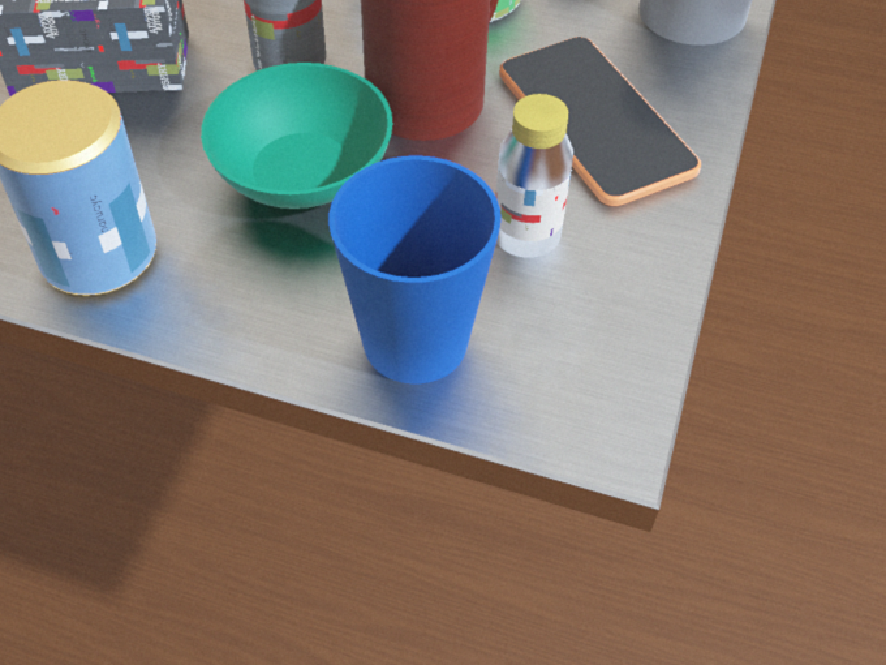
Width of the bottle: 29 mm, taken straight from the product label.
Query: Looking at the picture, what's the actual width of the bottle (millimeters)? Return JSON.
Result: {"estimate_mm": 29}
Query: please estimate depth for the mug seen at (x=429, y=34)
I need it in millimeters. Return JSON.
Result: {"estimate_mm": 481}
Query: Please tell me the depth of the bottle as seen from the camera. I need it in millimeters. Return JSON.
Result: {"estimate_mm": 444}
